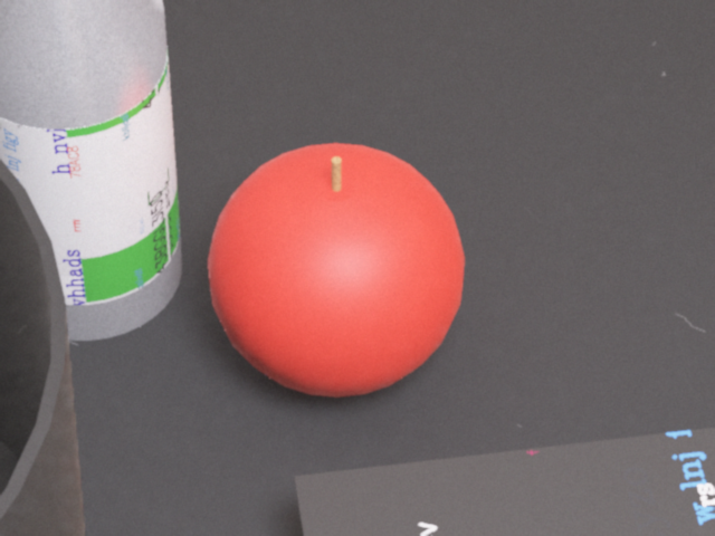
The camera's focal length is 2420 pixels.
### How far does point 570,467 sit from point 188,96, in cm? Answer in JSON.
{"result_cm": 19.2}

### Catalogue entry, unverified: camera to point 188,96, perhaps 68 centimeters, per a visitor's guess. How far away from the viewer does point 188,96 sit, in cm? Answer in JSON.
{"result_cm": 72.8}

